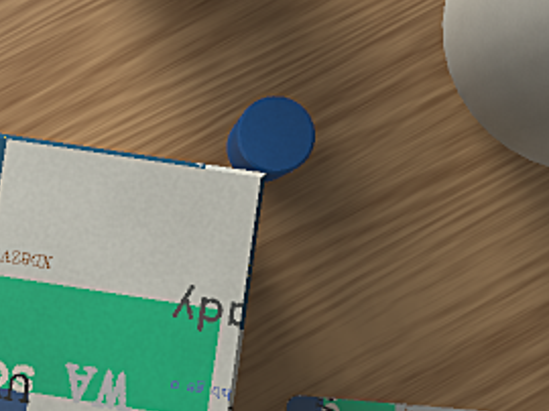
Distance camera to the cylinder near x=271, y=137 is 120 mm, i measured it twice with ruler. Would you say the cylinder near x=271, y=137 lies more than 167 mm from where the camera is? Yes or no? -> no
